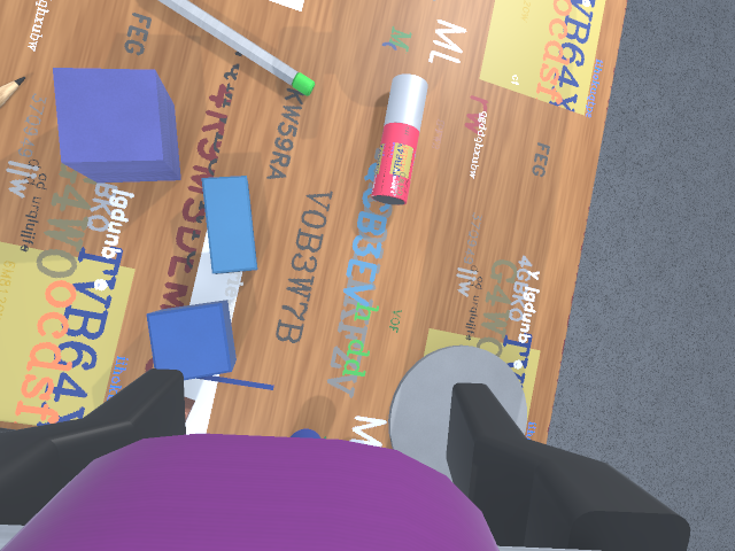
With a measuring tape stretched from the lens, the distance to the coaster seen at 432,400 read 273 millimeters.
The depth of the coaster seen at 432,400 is 273 millimeters.
